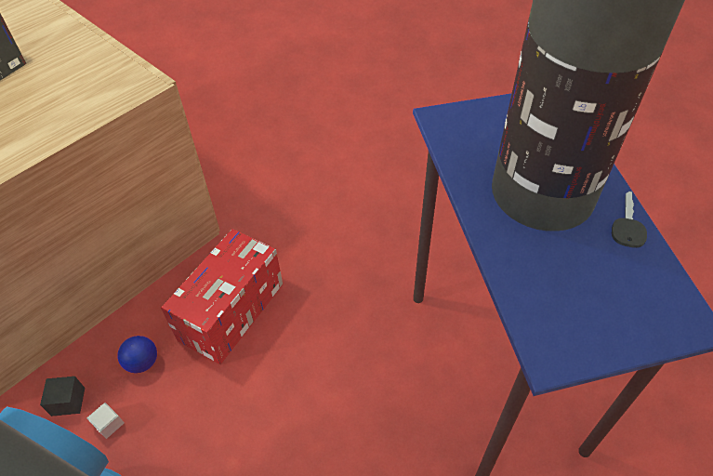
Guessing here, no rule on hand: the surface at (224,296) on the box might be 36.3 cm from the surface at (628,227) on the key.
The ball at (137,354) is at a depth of 72.5 cm.
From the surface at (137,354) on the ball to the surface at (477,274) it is 43 cm.
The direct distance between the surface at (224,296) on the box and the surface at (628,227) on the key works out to 44.1 cm.
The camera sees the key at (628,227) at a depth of 49.5 cm.
